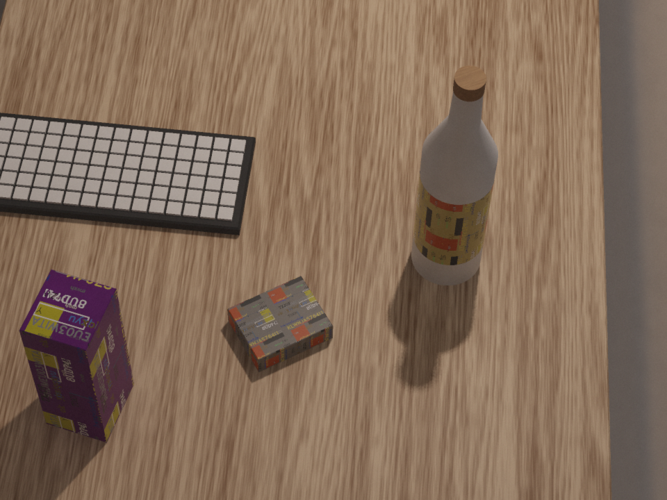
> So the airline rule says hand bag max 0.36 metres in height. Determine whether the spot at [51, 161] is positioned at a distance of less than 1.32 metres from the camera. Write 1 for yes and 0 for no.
0
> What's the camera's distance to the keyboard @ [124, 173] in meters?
1.75 metres
